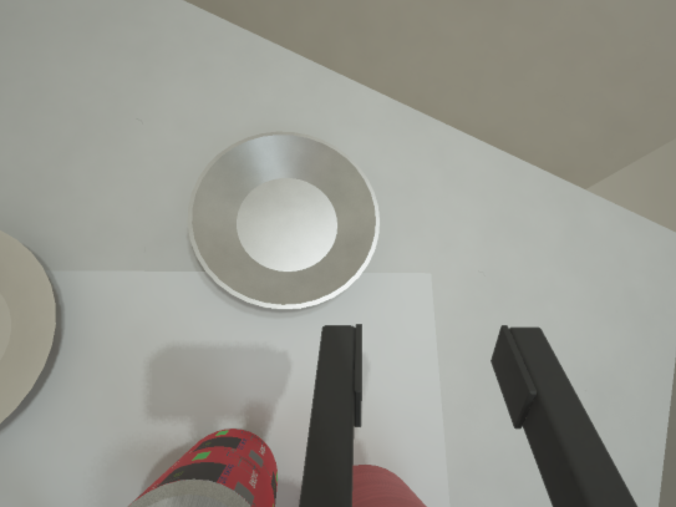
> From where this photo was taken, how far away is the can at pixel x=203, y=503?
Maybe 148 millimeters.
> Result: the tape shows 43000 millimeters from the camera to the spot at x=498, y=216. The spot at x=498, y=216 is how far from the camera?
43000 millimeters can't be right. It looks like about 339 millimeters.
